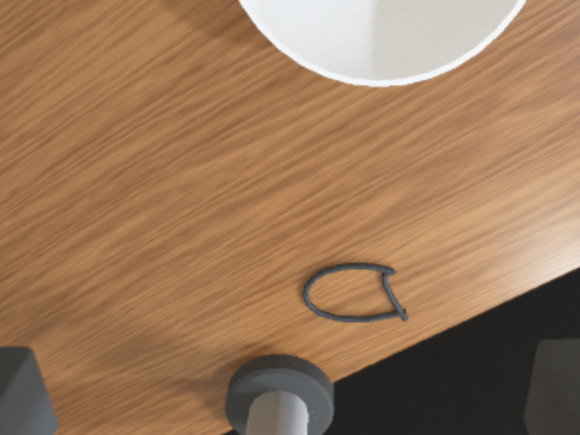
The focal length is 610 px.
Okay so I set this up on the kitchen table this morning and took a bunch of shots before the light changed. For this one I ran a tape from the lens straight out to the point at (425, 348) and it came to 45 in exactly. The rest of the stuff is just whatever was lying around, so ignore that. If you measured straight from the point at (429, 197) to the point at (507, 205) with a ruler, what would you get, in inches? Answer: 3.1 in.
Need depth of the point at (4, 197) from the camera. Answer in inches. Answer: 24.4 in.
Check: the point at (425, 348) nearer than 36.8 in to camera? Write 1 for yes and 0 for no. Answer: 0
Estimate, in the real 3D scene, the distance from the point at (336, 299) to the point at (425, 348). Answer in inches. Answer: 22 in.
